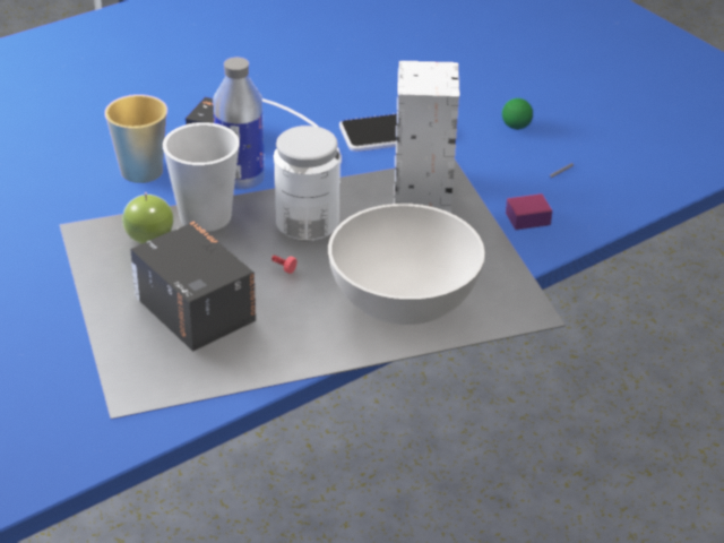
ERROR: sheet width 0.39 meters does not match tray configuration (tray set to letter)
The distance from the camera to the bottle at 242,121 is 1.74 meters.
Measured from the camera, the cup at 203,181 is 1.67 meters away.
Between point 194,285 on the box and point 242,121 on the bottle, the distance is 0.29 meters.
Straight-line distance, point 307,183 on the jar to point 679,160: 0.53 meters.
